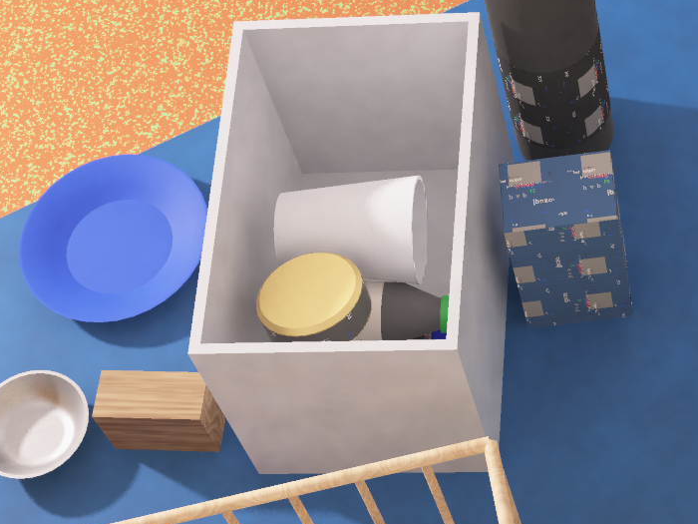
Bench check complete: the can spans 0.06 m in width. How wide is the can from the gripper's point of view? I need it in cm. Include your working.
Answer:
True span = 6.0 cm (given)
There's nothing to calculate: the width is 6.0 cm.
